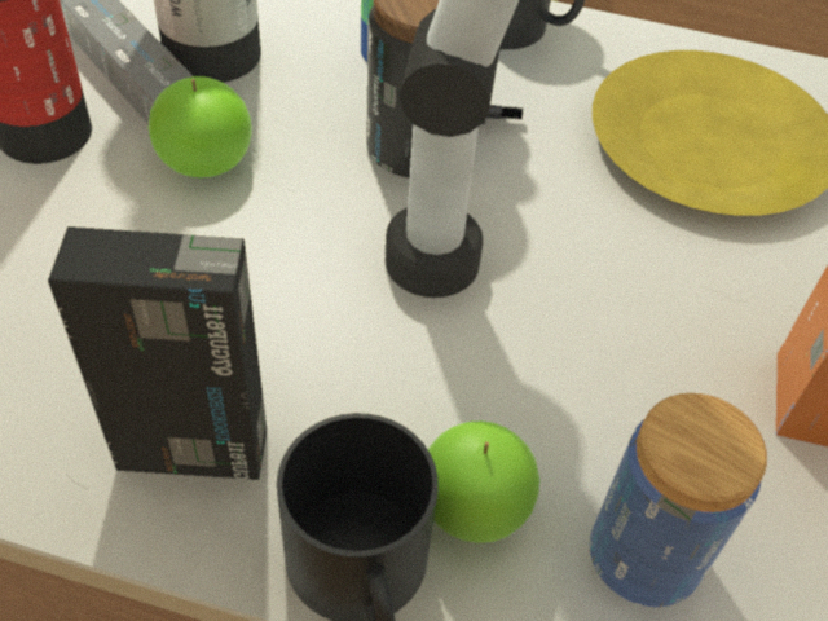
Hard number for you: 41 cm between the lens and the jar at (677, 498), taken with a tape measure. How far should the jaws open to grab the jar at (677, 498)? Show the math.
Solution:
Depth = 41.0 cm, as given
Edges: (618, 471), (735, 529)
Size in the image = √((735 - 618)² + (529 - 471)²) = 131 px
Focal length ≈ 990 px
Actual size = depth × size in the image / focal length = 41.0 × 131 / 990 = 5.4 cm
